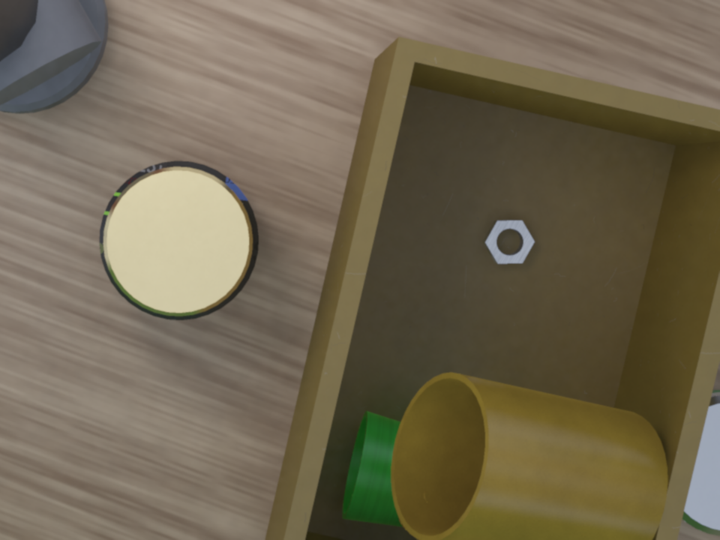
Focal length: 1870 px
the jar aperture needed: 9 cm
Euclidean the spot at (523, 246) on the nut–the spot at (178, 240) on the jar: 23 cm
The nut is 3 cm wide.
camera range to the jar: 98 cm
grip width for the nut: 3 cm
